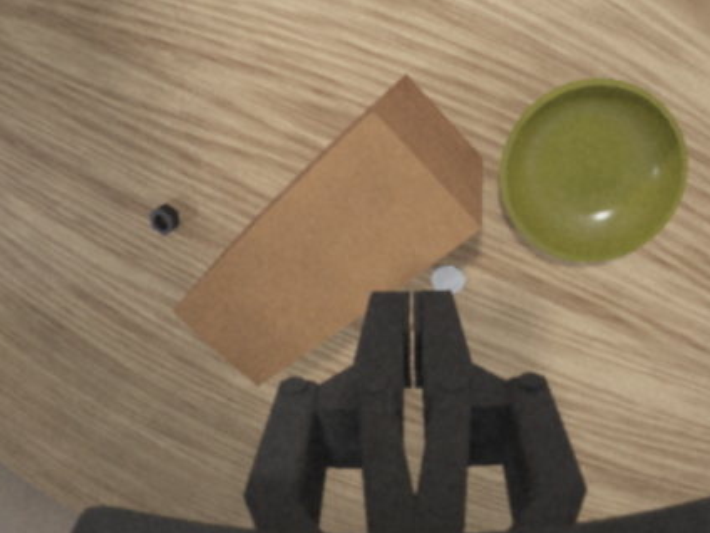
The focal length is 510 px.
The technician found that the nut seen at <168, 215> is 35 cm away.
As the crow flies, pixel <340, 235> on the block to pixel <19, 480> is 97.2 cm.
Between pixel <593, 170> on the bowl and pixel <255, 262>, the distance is 19.7 cm.
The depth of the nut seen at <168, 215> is 35 cm.
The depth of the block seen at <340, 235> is 22.8 cm.
